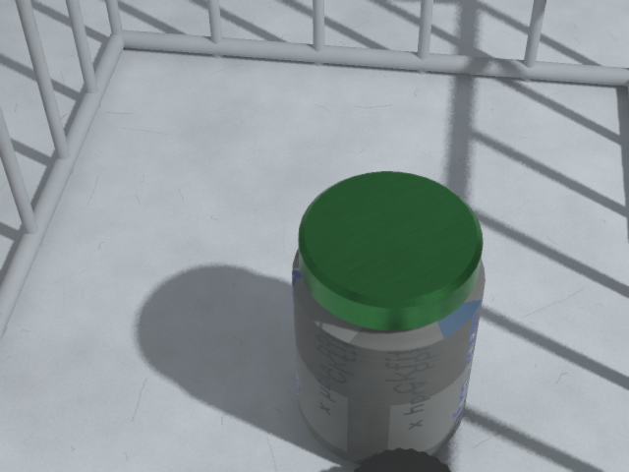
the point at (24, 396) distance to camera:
16.1 inches
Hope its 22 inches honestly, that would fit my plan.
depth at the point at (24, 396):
16.1 inches
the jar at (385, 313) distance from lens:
12.5 inches
